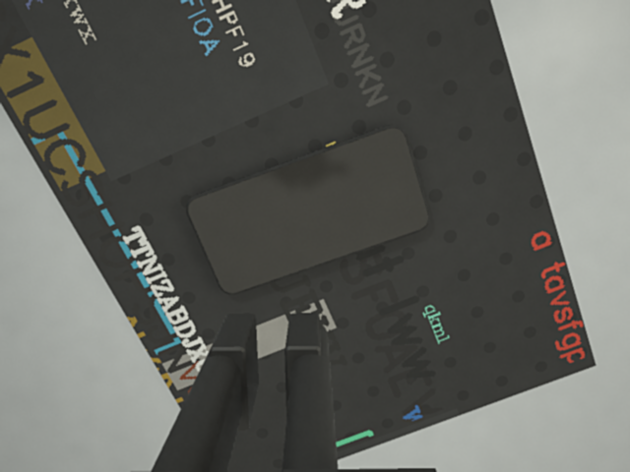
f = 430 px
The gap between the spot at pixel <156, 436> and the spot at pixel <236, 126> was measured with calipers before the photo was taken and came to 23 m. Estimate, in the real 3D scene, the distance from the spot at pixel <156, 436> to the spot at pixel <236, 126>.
I think there's been a mix-up: it looks like 23 centimeters, not 23 m.
